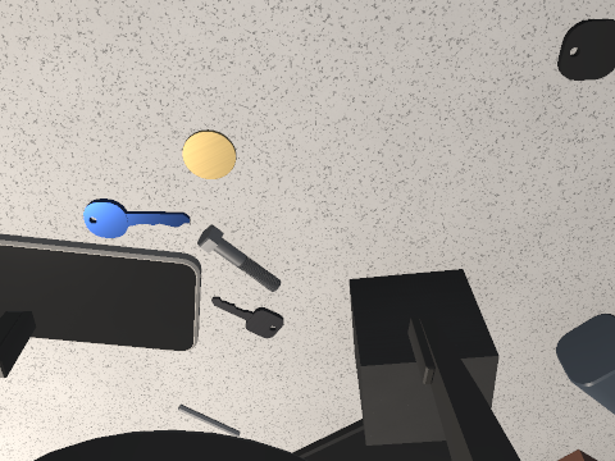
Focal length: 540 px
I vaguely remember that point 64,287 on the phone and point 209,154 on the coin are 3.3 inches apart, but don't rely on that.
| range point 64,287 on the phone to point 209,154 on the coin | 4.4 inches |
